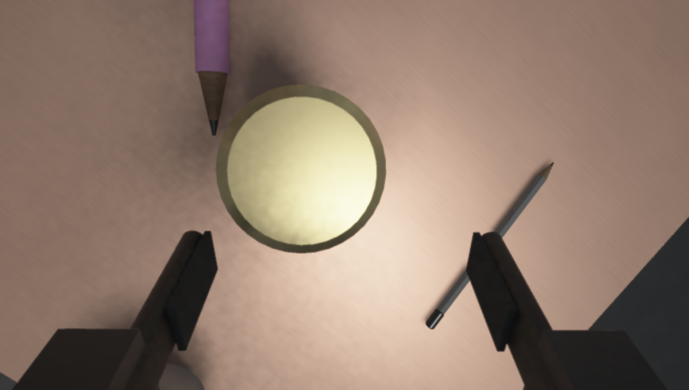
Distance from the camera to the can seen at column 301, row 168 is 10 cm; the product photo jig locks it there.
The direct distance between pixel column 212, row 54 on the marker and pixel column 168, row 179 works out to 6.2 cm.
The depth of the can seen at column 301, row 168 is 10 cm.
